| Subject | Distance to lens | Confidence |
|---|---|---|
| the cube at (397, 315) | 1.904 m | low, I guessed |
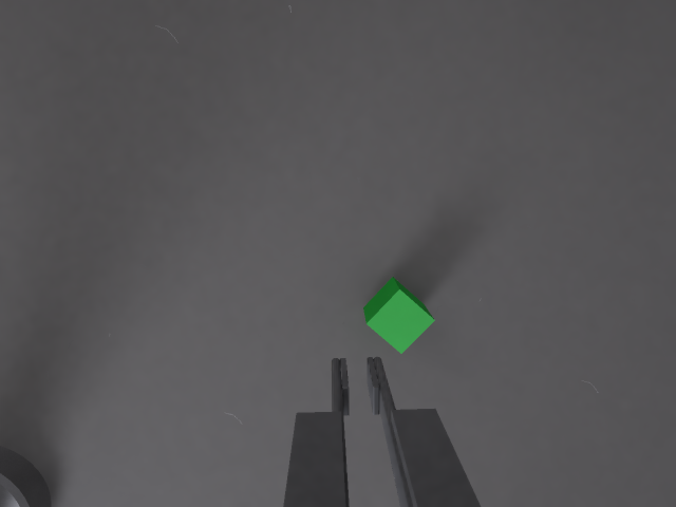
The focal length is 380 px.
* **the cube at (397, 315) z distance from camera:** 0.221 m.
